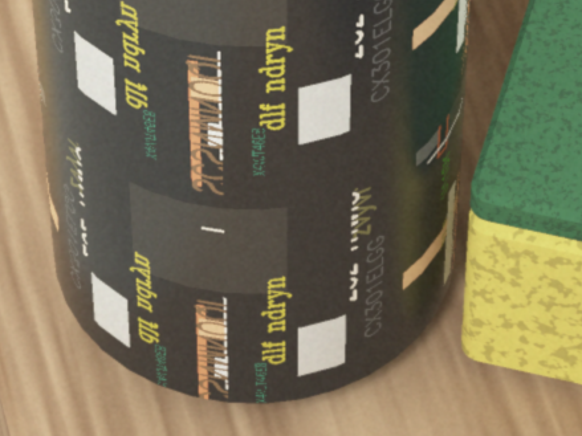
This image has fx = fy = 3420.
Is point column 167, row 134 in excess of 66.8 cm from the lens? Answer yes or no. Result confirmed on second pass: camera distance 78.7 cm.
Yes.
